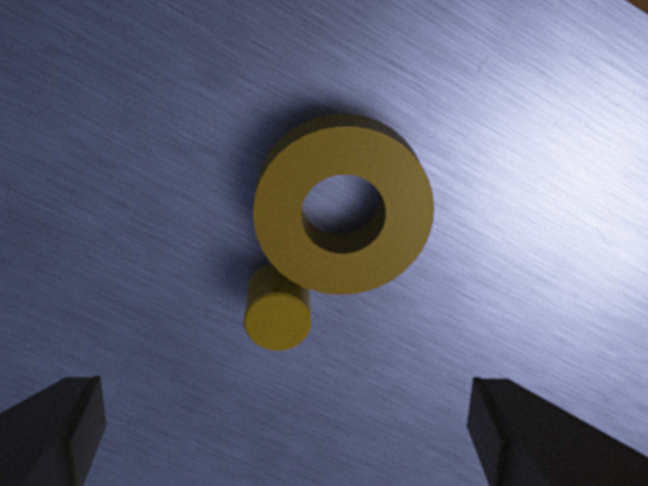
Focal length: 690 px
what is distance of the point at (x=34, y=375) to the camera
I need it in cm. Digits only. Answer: 30.8
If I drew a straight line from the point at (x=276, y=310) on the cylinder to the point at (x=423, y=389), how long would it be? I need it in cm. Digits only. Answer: 9.3
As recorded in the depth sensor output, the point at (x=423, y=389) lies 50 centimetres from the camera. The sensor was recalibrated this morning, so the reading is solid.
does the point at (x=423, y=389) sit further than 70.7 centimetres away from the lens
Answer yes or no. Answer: No.
